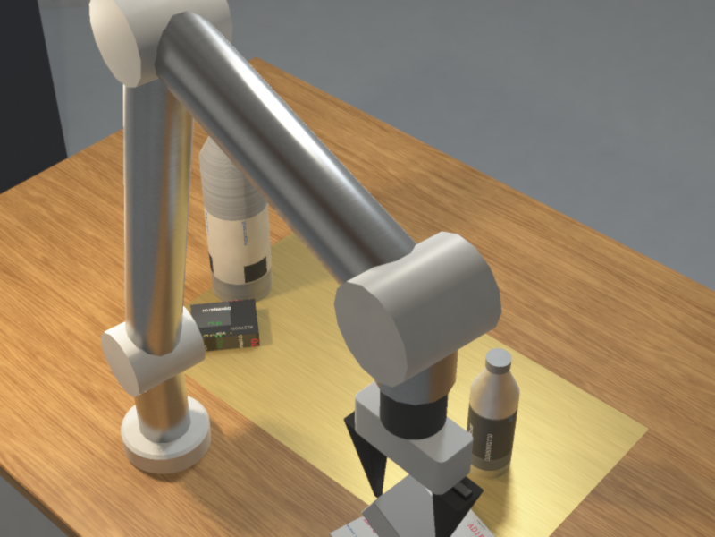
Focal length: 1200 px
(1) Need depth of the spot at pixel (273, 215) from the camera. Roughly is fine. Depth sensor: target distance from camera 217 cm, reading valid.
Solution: 217 cm.
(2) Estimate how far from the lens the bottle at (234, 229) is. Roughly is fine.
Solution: It's 188 cm away.
